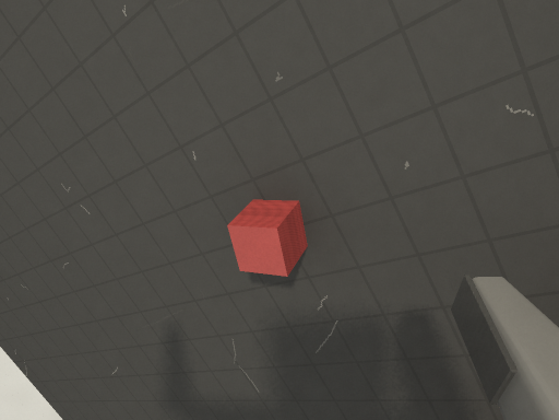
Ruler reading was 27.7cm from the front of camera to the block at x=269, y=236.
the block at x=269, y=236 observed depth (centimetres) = 27.7
